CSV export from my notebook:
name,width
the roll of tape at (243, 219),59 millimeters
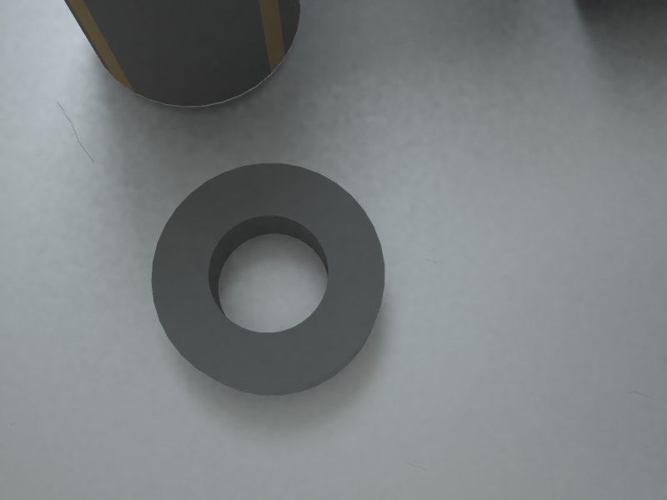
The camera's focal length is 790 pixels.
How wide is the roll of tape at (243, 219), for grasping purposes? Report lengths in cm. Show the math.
Physical size = 5.9 cm (as stated)
So the width is 5.9 cm.
